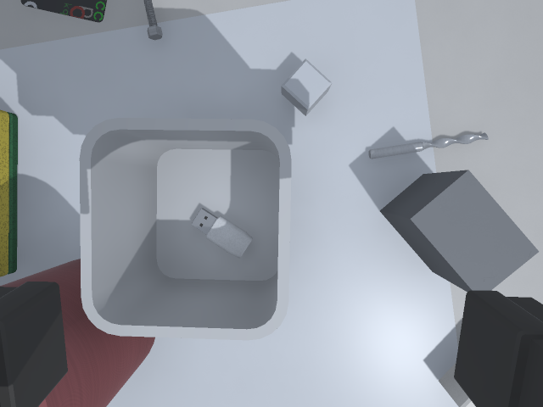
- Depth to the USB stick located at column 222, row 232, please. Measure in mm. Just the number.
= 210
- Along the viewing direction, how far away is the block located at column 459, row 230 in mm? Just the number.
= 163
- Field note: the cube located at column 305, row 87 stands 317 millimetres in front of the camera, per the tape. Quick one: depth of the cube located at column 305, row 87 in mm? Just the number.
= 317
